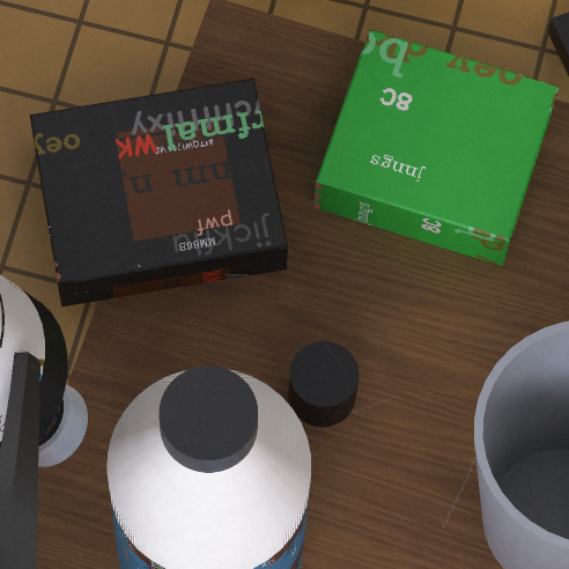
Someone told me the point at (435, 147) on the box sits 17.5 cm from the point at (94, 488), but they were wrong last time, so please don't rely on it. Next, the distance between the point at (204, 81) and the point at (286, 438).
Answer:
About 23.4 cm.
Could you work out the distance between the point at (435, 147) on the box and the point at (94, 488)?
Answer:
About 17.9 cm.
